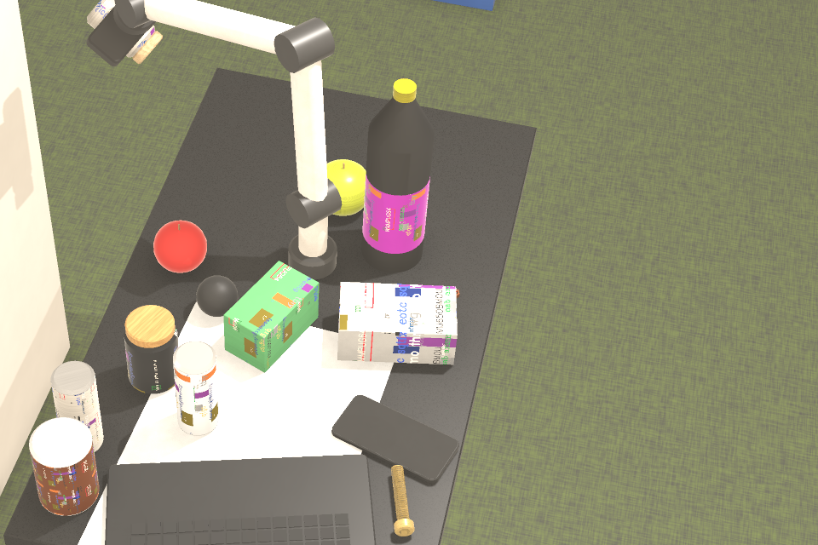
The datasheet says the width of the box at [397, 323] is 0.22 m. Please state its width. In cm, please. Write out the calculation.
Physical span = 22.0 cm (your figure)
There's nothing to calculate: the width is 22.0 cm.
